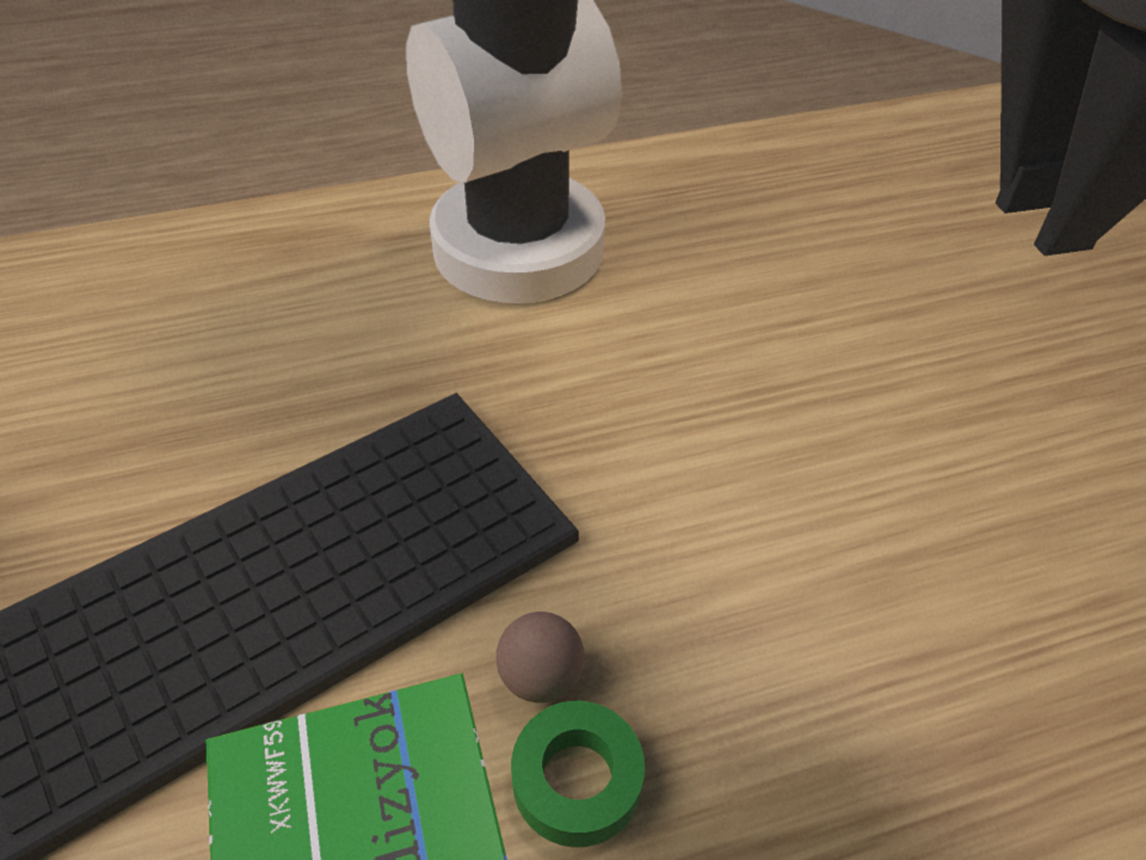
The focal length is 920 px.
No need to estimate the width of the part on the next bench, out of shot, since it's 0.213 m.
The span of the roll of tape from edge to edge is 0.059 m.
